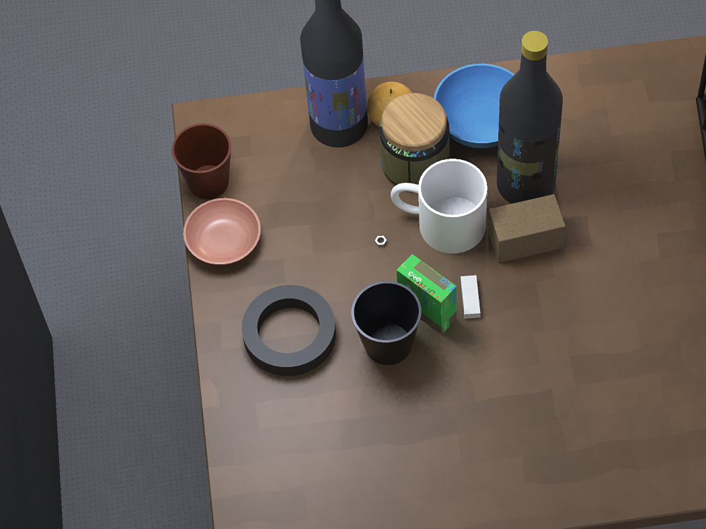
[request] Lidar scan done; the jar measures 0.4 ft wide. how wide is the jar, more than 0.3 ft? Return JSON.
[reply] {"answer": true}
